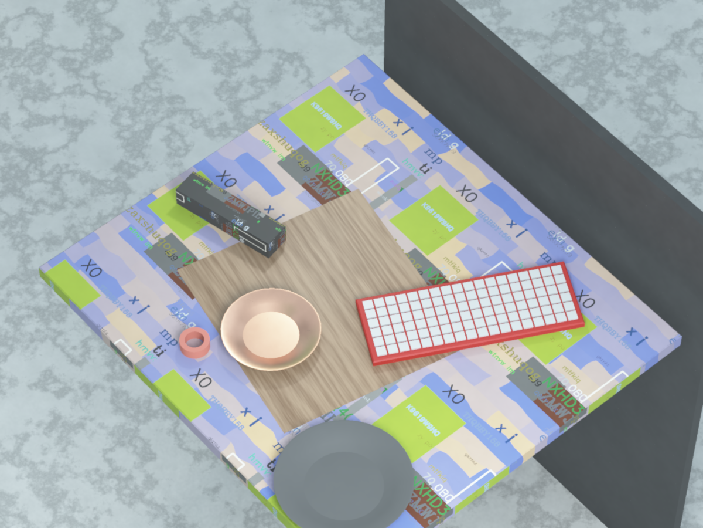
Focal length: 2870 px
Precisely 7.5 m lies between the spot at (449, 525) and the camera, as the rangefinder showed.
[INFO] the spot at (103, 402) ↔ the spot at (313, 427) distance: 1.6 m.
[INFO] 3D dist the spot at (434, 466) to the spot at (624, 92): 2.4 m.
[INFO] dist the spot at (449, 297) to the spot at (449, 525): 1.2 m.
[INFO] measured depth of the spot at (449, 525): 7.5 m.
